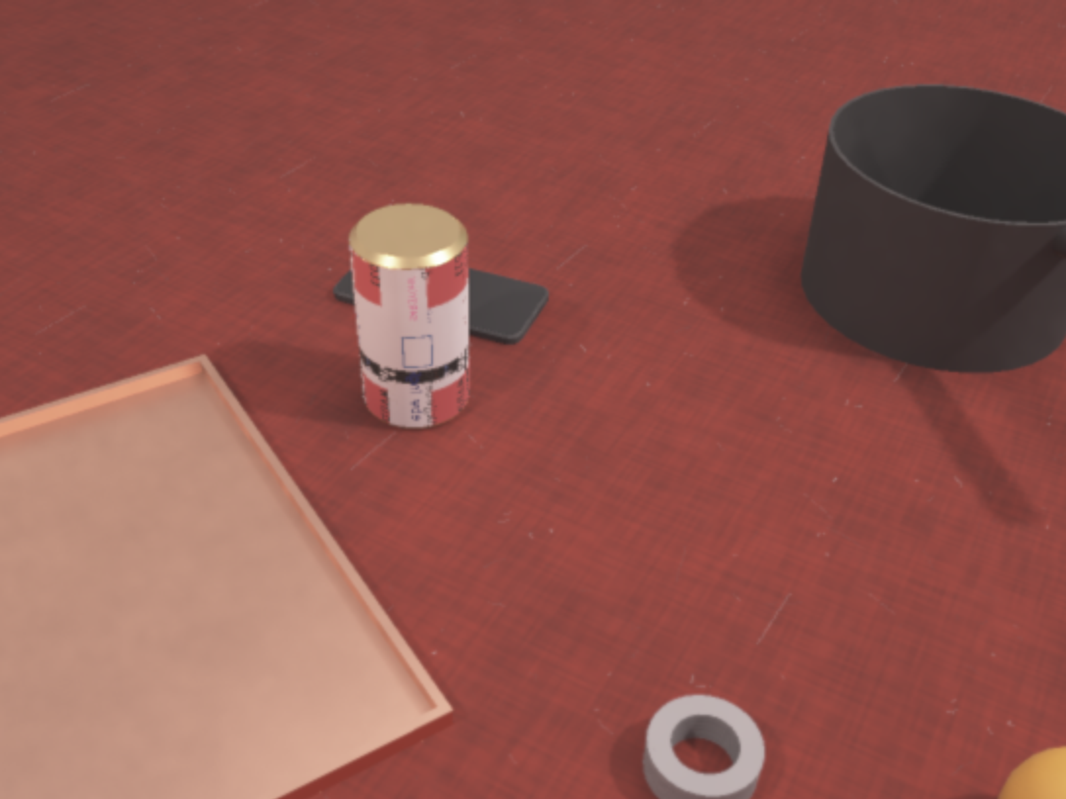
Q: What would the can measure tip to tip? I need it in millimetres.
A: 132 millimetres.
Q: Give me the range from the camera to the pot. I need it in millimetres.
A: 702 millimetres.
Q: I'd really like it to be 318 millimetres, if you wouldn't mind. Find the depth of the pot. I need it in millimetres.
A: 702 millimetres.
